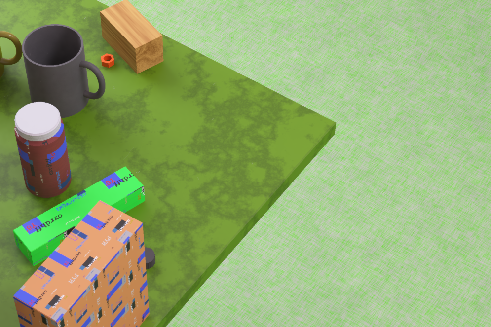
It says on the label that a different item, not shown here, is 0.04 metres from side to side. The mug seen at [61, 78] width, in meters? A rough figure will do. 0.1 metres.
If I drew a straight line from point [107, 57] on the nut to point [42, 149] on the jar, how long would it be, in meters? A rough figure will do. 0.3 metres.
